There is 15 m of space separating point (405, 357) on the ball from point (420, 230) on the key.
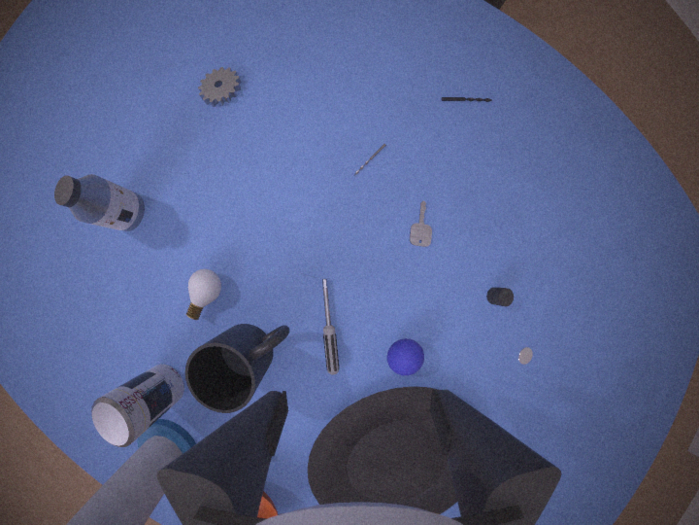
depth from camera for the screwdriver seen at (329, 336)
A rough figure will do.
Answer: 35 cm.
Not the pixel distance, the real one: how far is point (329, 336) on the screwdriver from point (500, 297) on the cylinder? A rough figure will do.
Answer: 21 cm.
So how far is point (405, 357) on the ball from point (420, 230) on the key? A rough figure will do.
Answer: Roughly 15 cm. The 15 m figure must have the wrong number or unit.
